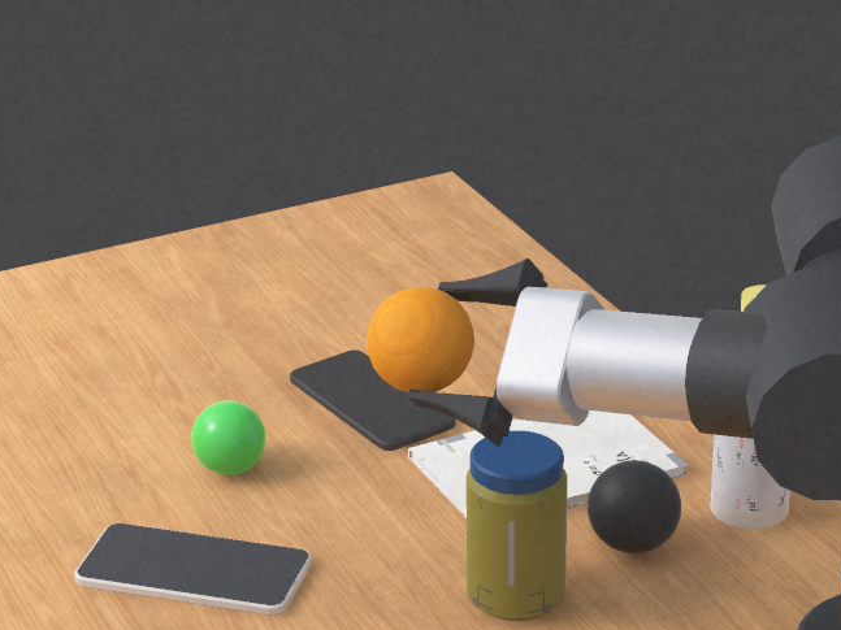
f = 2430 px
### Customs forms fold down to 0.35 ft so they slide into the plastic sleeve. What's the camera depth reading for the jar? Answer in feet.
about 5.3 ft

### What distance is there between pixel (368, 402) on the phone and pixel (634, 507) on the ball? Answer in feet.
about 1 ft

